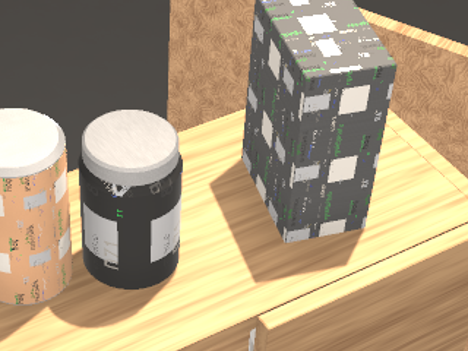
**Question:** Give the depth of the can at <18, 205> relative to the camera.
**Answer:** 73.8 cm.

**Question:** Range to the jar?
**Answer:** 75.6 cm.

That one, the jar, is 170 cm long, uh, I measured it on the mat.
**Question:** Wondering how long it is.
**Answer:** 170 cm can't be right. It looks like about 12.1 cm.

